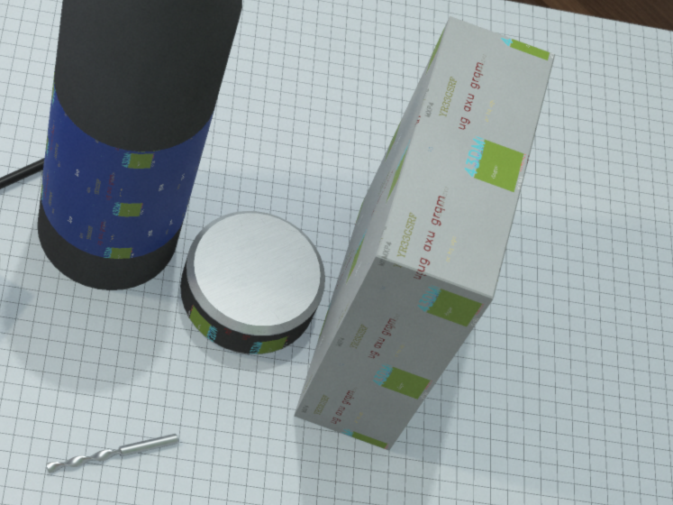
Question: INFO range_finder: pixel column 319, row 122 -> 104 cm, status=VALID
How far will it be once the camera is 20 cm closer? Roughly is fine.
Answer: 84 cm

